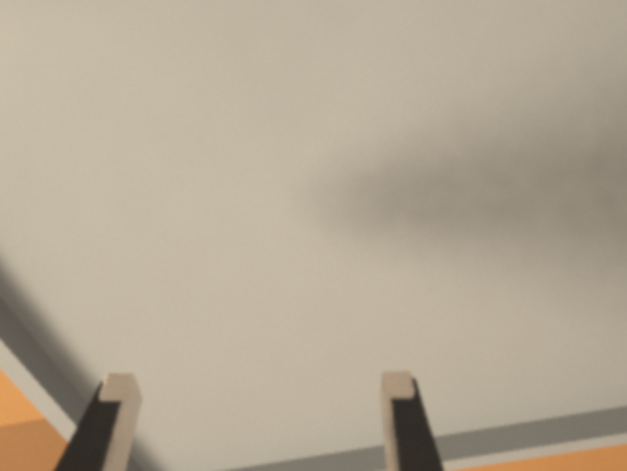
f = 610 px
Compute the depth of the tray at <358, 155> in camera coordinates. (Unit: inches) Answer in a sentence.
The camera is 5.5 in from the tray at <358, 155>.
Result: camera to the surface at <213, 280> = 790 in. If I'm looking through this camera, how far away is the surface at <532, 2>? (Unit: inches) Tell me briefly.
4.7 in or so.
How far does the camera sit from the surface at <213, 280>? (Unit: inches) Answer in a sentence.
About 6.5 in, going by the photo. Is 790 in a typo?
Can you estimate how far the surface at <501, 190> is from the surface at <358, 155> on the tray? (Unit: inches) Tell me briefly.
Somewhere around 1.4 in.
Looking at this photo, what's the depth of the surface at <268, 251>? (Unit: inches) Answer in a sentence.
It's about 6.2 in away.
